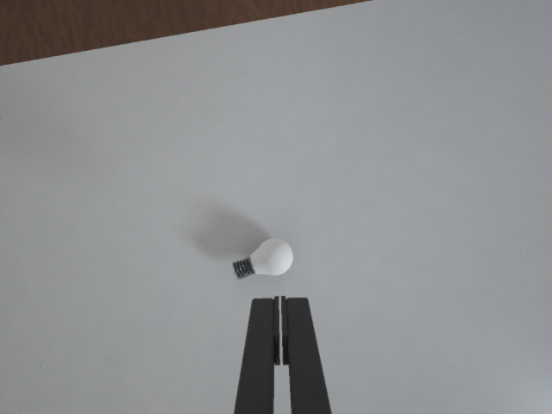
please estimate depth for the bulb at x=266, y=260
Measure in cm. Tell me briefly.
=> Depth: 15.4 cm.
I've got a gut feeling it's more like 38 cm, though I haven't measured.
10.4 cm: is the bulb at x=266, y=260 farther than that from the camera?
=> Yes
